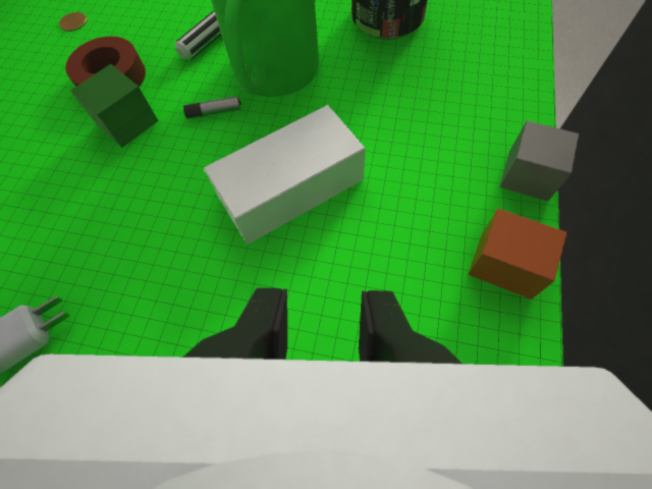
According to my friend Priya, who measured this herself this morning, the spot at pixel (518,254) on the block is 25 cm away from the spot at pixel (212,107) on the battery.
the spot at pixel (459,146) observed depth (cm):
31.4
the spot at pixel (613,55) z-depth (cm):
84.6
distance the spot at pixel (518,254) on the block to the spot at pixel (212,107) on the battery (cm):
25
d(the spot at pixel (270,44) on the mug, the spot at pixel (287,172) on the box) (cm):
10.6
